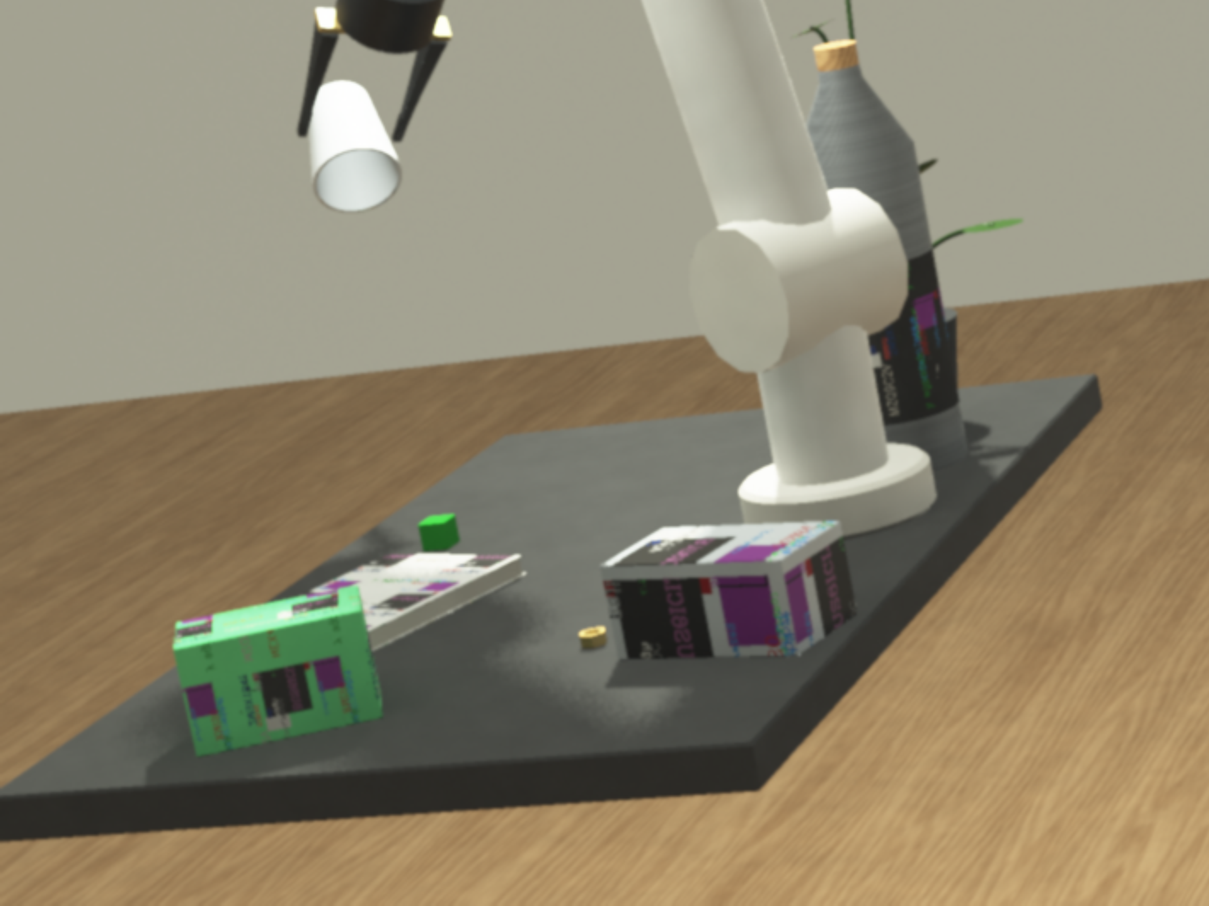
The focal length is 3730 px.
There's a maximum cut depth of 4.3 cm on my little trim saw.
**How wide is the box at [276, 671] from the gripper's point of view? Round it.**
12 cm.

